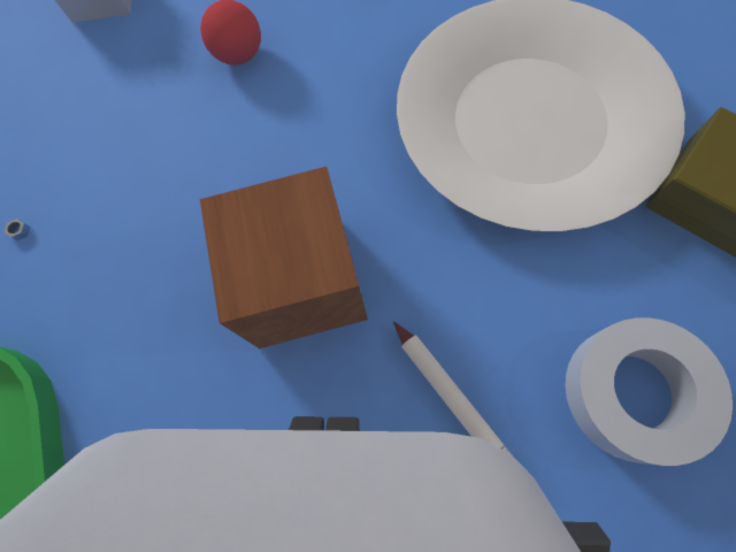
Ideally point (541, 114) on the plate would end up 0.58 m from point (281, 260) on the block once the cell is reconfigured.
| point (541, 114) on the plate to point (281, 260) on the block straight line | 0.165 m |
